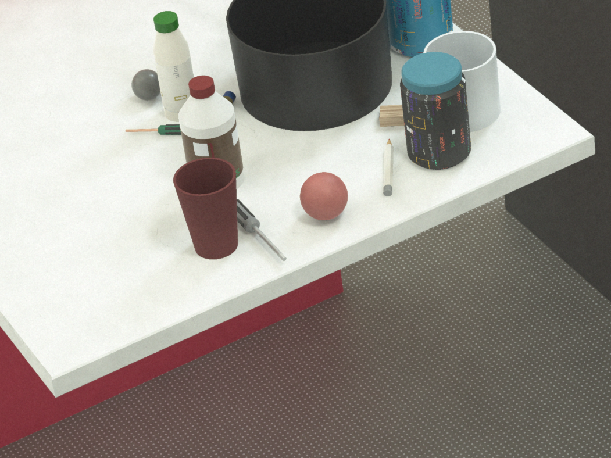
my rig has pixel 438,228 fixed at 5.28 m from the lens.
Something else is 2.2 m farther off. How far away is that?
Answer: 7.48 m
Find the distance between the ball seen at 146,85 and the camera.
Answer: 4 m
